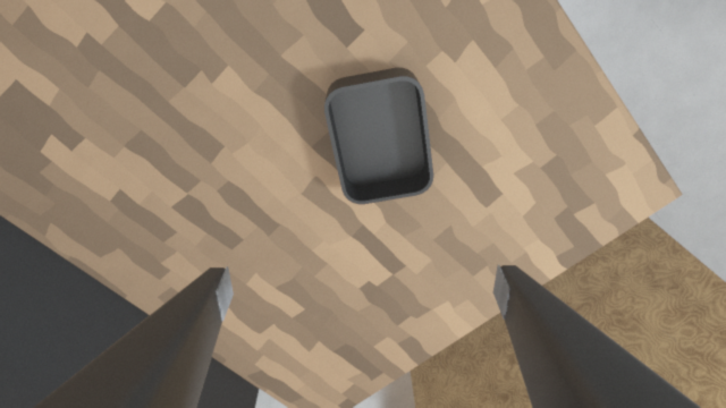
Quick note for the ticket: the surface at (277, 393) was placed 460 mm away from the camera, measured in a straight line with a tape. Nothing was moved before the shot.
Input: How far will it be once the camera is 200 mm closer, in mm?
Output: 260
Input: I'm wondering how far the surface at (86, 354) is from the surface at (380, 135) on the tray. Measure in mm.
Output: 411
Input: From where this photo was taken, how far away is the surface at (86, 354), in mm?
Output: 495
